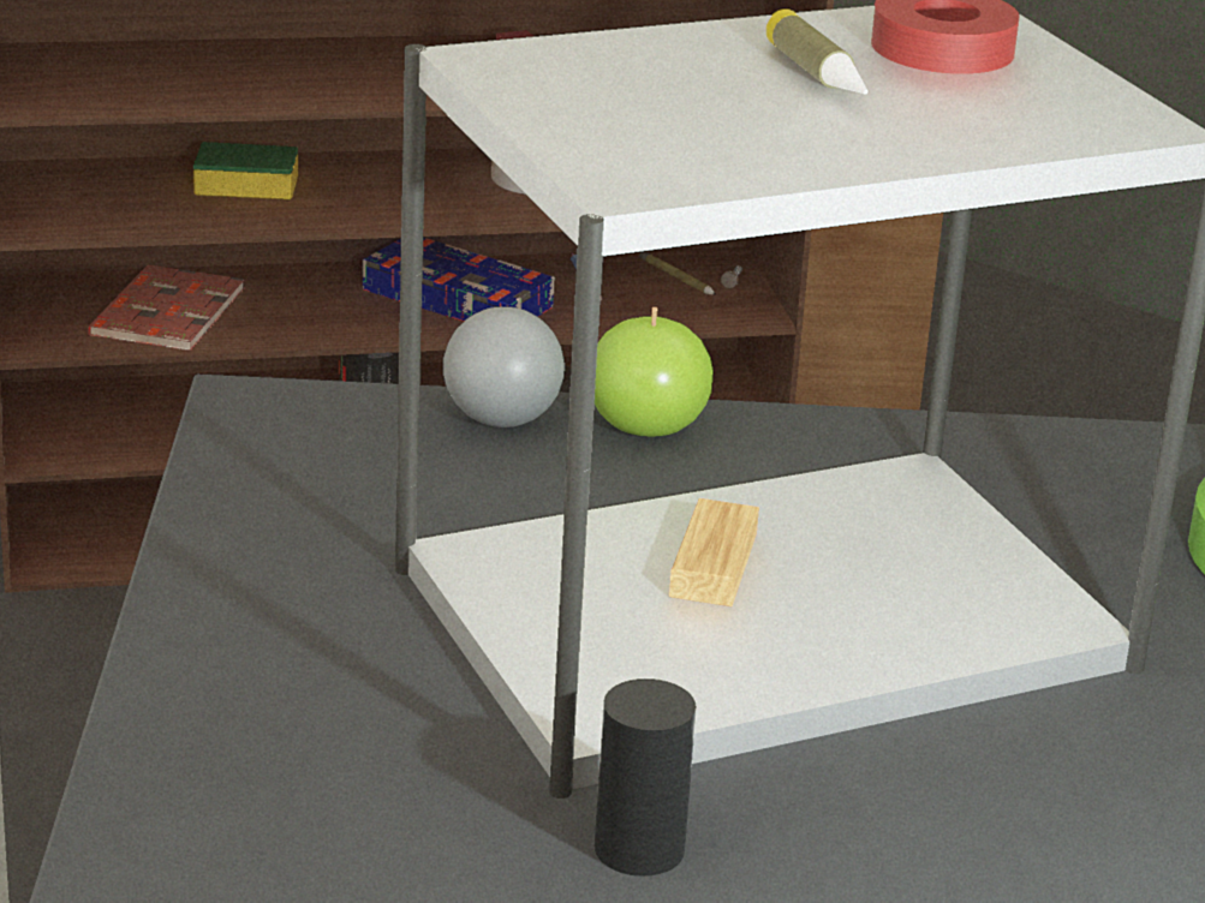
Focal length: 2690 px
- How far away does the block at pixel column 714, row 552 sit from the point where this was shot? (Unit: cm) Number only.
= 132.9
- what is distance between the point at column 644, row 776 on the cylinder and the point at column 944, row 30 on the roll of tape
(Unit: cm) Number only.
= 37.6
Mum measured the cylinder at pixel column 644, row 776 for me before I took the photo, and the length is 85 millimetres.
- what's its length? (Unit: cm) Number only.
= 8.5
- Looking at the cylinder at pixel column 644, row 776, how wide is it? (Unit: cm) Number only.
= 3.9
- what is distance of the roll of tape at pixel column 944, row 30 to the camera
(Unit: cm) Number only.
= 125.1
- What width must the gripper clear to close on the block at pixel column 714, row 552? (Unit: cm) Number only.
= 3.5
